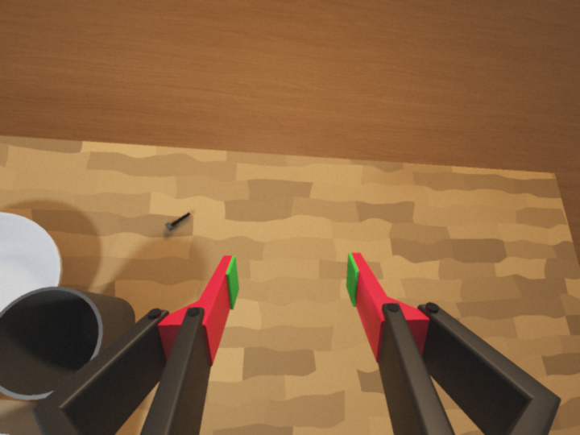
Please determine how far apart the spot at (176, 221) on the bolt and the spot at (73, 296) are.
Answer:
Estimated: 13.2 centimeters.
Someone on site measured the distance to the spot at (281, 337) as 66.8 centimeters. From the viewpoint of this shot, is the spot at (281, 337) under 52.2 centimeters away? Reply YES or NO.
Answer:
NO
